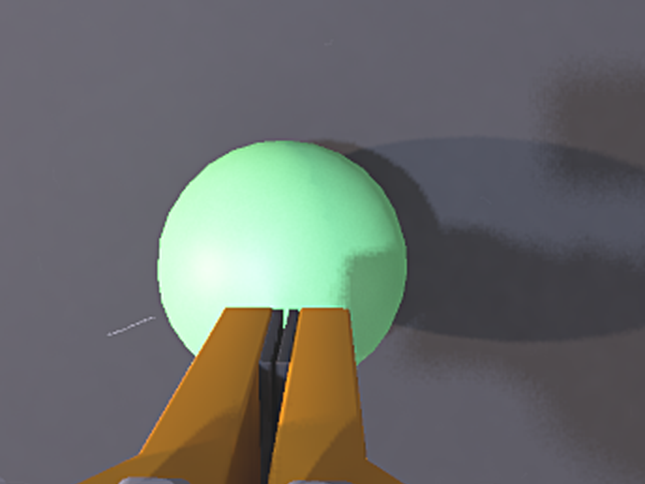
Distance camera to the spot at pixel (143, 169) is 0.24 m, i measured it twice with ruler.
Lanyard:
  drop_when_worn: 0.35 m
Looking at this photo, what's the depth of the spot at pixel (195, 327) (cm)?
roughly 18.6 cm
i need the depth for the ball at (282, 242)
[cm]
roughly 17.5 cm
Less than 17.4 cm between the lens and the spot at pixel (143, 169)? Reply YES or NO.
NO
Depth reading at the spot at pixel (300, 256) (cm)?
roughly 17.5 cm
